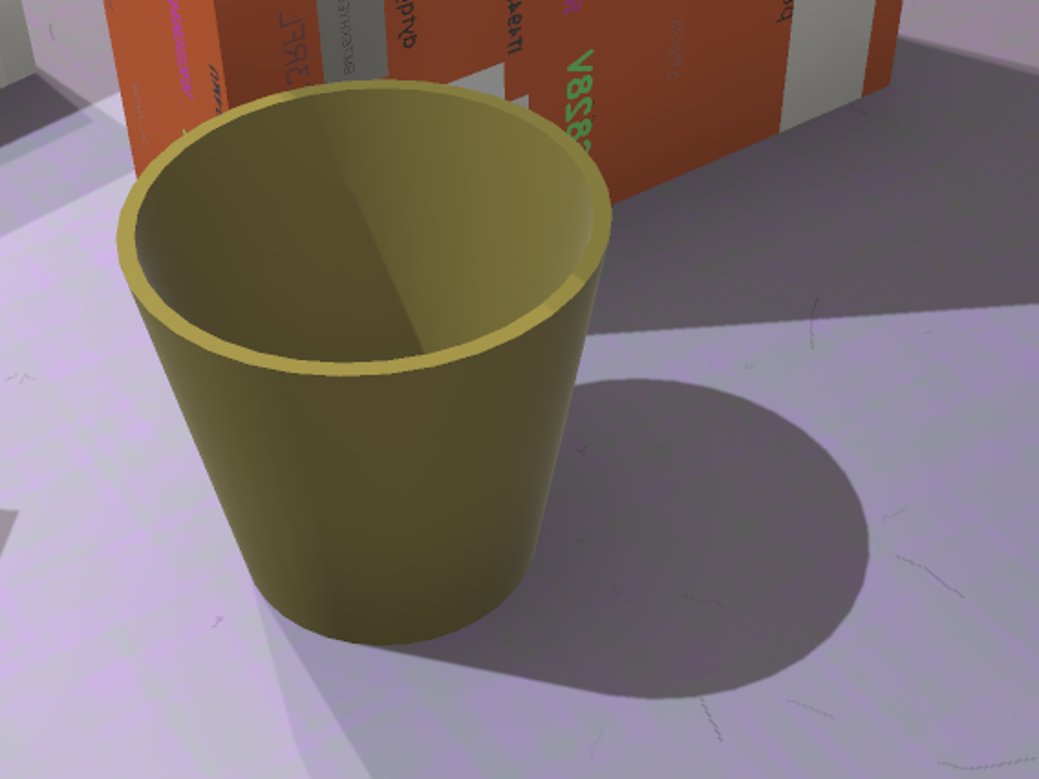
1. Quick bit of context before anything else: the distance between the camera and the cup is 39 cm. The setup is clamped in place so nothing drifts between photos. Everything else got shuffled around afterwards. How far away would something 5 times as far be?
195 cm
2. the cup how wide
8.6 cm
